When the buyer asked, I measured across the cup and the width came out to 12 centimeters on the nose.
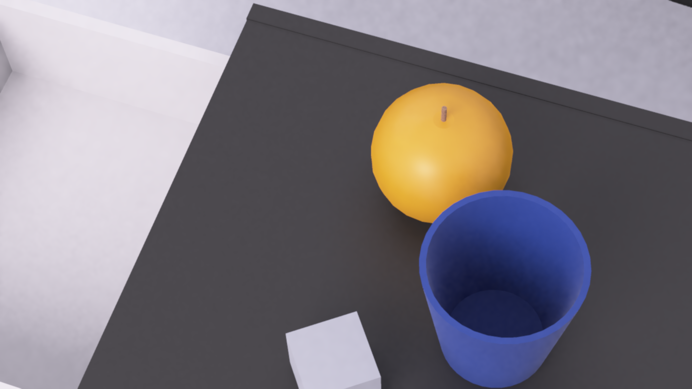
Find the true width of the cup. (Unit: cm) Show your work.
True span = 12.0 cm (given)
Answer: 12.0 cm
